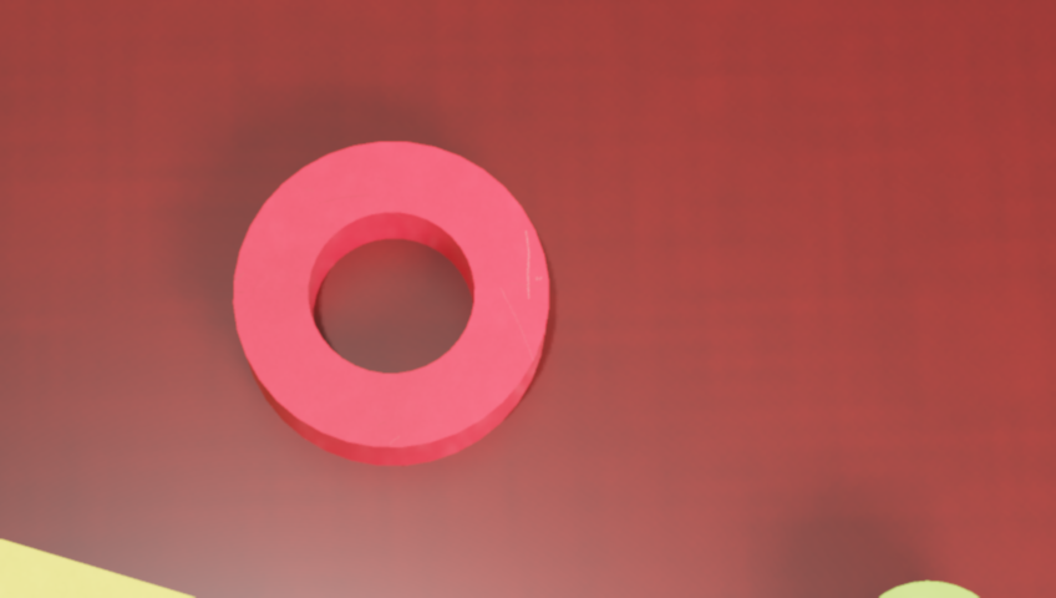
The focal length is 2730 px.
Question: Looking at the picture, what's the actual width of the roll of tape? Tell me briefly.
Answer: The span of the roll of tape from edge to edge is 6 cm.

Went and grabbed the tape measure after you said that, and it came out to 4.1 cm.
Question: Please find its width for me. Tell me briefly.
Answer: Edge to edge, the roll of tape spans 4.1 cm.

